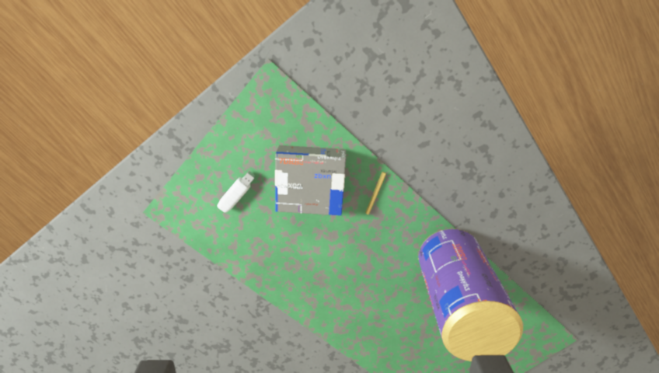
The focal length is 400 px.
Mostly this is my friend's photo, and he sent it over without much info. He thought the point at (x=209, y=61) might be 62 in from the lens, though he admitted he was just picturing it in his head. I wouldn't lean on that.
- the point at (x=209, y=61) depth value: 50.2 in
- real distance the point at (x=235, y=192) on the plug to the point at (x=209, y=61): 39.4 in
